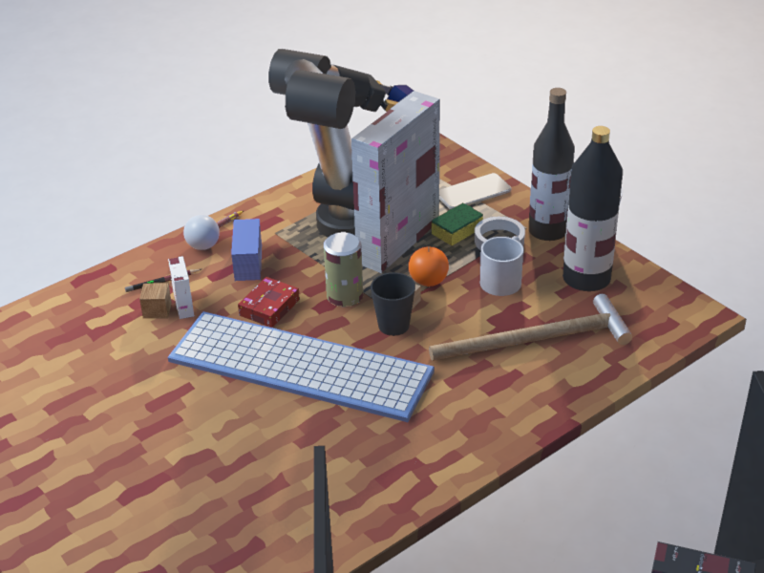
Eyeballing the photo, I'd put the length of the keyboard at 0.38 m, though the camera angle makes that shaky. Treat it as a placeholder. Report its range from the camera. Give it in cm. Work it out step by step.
Physical size ~ 43.3 cm
Edge pixels: (184, 335), (421, 394)
Size in pixels = sqrt((421 - 184)**2 + (394 - 335)**2) = 244 px
Focal length ~ 1270 px
Distance from the camera = focal length * physical size / size in pixels = 1270 * 43.3 / 244 = 225.4 cm
